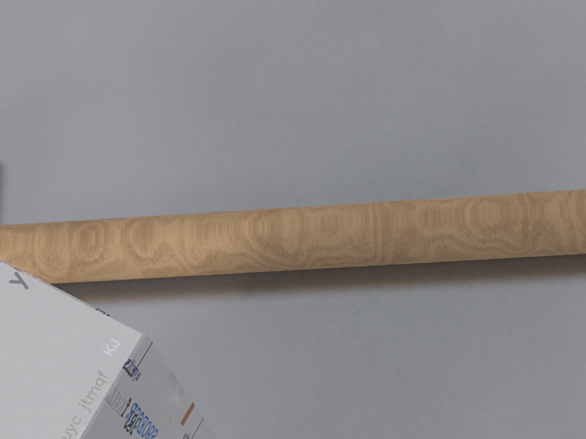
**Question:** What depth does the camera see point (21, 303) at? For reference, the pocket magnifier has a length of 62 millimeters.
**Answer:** 414 millimeters

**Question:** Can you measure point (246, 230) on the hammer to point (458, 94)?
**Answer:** 111 millimeters

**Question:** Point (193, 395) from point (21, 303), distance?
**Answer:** 157 millimeters

